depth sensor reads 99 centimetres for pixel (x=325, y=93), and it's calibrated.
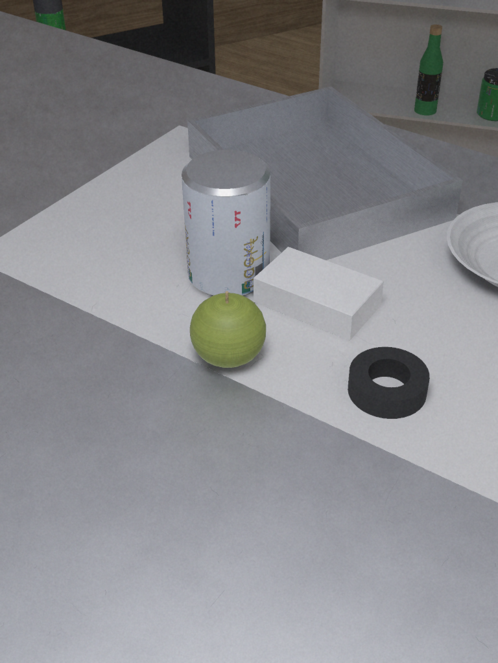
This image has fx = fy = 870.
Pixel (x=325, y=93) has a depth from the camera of 99 centimetres.
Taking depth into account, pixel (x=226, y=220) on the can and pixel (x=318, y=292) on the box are 9.8 centimetres apart.
